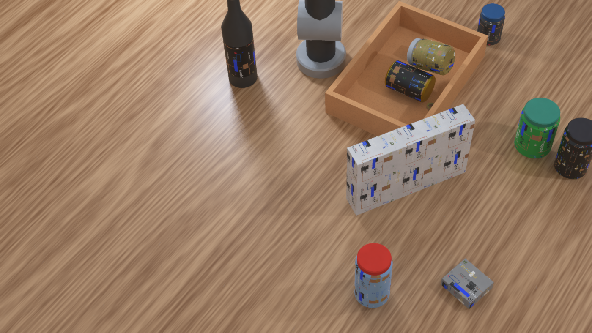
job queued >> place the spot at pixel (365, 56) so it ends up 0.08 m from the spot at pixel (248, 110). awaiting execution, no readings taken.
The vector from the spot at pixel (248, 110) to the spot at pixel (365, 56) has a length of 0.33 m.
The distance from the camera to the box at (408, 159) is 1.96 m.
